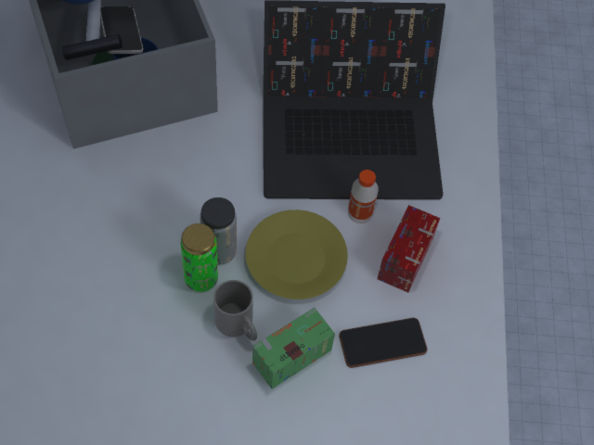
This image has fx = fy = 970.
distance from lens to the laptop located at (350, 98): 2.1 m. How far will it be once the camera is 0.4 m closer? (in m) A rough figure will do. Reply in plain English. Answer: Going by the figure you gave, it's 1.7 m.
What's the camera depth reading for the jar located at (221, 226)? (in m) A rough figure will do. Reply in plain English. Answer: The camera is 1.8 m from the jar located at (221, 226).
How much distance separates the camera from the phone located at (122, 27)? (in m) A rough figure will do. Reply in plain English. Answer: 2 m from the camera.
